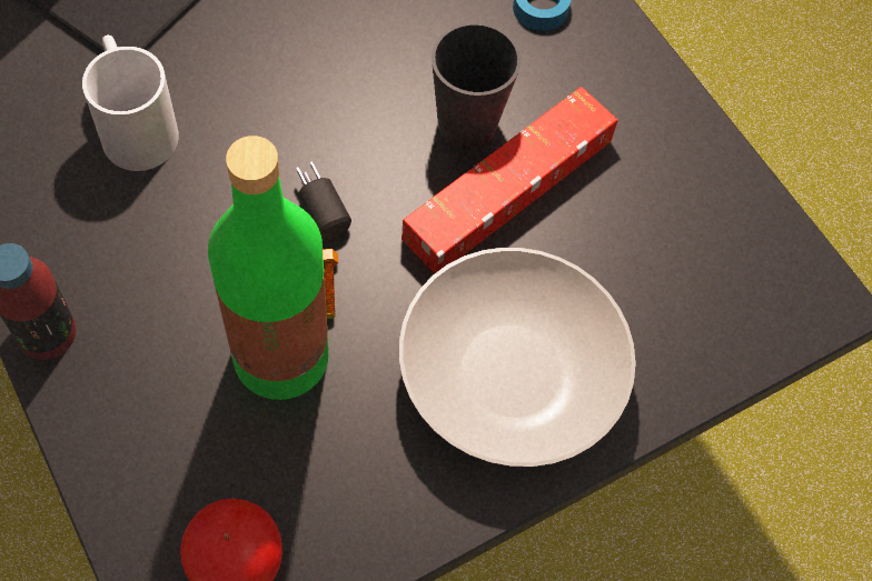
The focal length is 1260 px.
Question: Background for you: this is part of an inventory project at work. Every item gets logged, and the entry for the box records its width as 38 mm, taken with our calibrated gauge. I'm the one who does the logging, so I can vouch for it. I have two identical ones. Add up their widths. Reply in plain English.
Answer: Going by the figure you gave, it's 76 mm.

